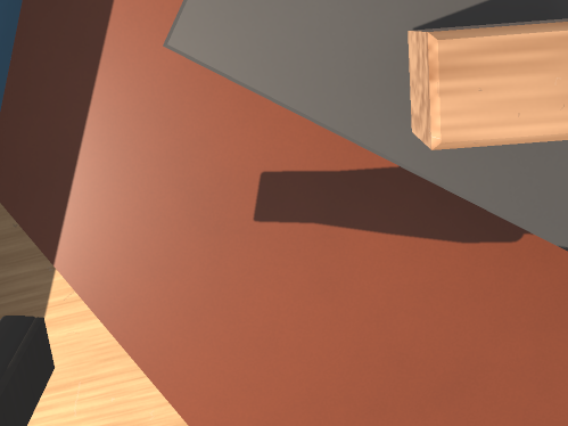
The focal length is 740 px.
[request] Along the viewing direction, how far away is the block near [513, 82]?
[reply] 0.122 metres
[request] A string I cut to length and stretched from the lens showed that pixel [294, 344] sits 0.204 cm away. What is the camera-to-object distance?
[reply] That 0.204 cm doesn't fit this picture. I'd estimate 0.204 metres.
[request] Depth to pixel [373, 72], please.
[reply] 0.146 metres
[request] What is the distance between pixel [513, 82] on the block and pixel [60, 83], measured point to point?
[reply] 0.115 metres
